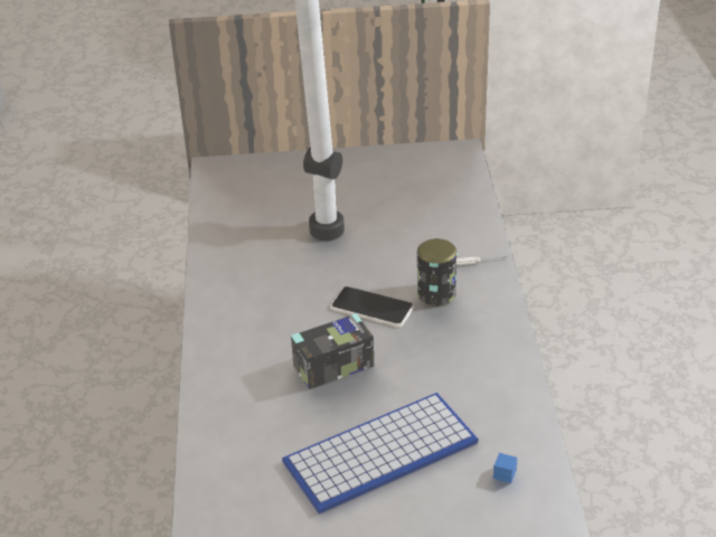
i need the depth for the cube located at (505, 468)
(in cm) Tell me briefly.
It's 203cm away.
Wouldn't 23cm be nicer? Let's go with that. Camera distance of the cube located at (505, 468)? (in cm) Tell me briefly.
It's about 203cm away.
